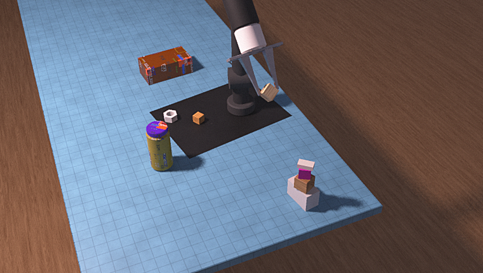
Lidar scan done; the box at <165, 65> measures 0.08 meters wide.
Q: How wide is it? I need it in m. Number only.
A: 0.08
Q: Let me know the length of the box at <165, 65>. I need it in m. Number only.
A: 0.14
